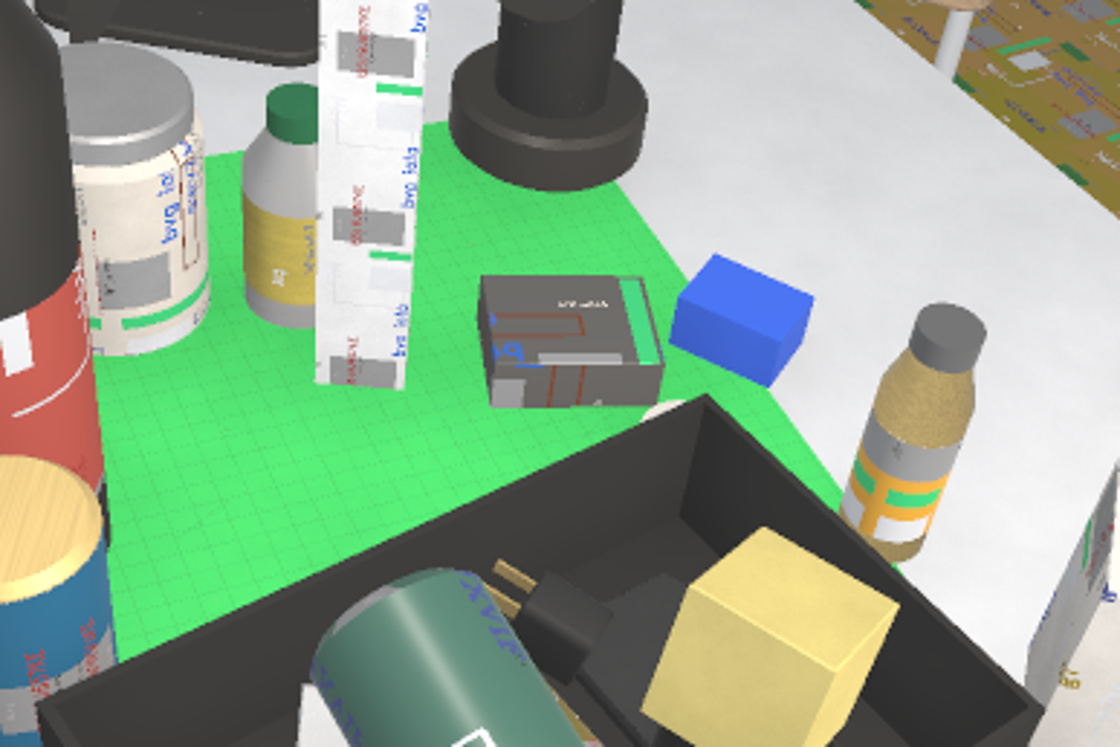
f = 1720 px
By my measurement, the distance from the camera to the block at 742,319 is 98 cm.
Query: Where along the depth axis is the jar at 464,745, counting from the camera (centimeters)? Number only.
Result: 62.3
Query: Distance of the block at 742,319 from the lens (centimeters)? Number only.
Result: 98
